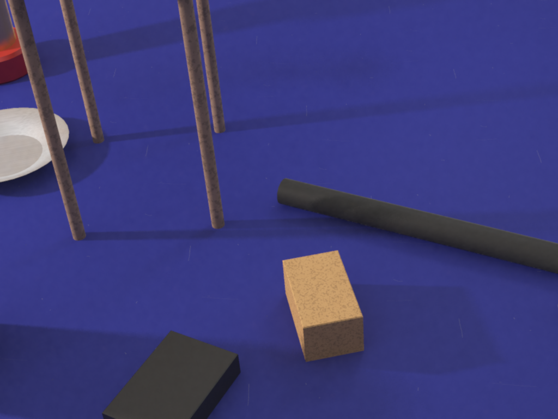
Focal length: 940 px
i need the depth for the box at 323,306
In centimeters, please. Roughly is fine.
73 cm.
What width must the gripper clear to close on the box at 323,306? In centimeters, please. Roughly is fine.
5 cm.
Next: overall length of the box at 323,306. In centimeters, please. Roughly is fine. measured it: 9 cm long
9 cm.
